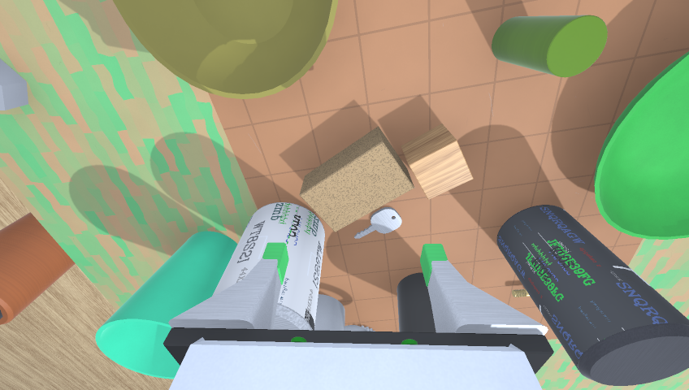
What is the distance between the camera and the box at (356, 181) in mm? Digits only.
201

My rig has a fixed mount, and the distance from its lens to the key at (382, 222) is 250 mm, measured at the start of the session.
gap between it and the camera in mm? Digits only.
250

